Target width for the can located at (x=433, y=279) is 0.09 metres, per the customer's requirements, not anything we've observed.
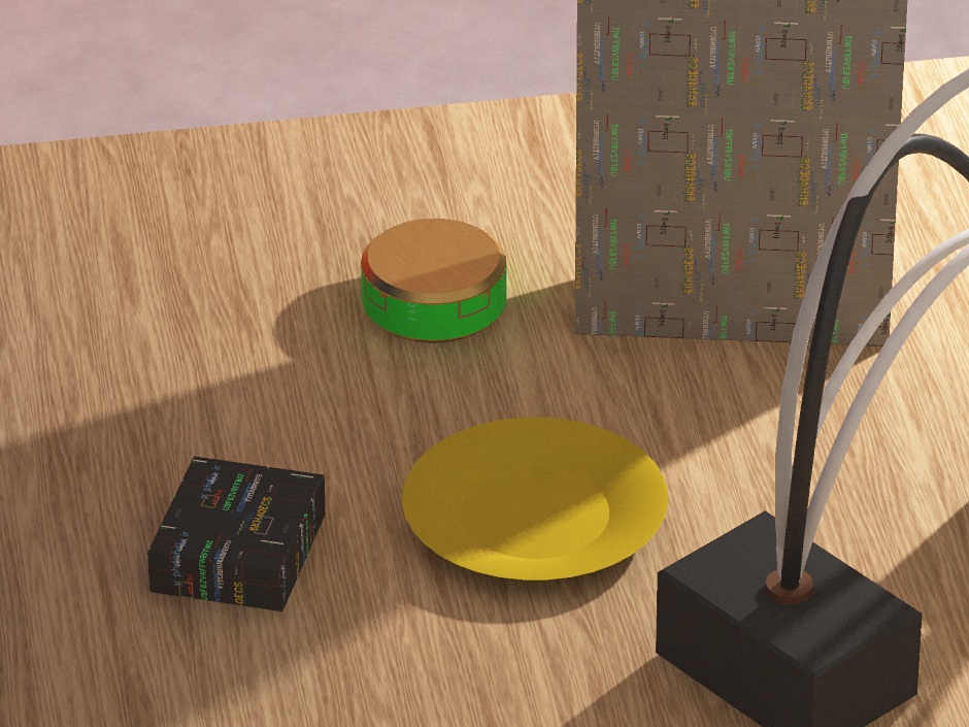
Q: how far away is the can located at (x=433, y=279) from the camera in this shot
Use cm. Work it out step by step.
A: Physical size ≈ 8.3 cm
Edges: (362, 280), (505, 280)
Apparent size = 505 - 362 = 143 px
Focal length ≈ 4840 px
Depth = focal length × physical size / apparent size = 4840 × 8.3 / 143 = 280.9 cm
